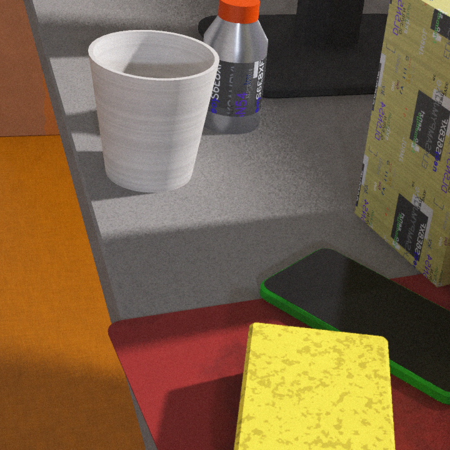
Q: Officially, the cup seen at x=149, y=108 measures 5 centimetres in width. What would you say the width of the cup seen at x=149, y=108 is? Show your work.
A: True span ≈ 5.0 cm (as stated)
There's nothing to calculate: the width is 5.0 cm.
